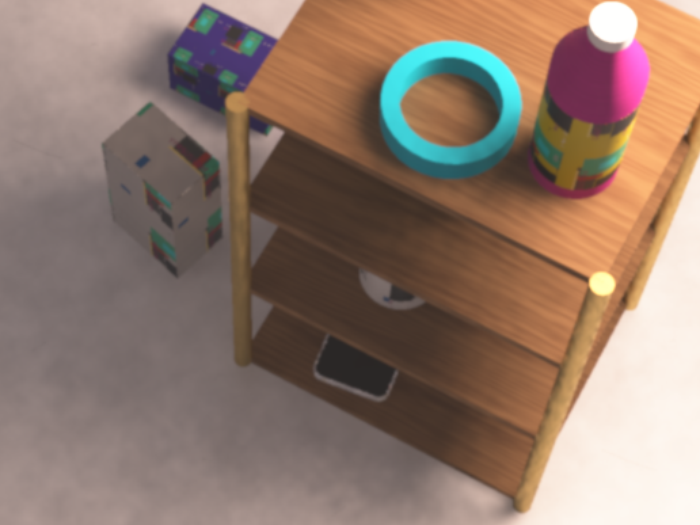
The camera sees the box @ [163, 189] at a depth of 6 ft.
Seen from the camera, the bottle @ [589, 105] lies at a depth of 4 ft.
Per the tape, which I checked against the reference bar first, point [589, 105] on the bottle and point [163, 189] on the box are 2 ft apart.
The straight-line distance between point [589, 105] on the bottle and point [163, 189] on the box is 2 ft.
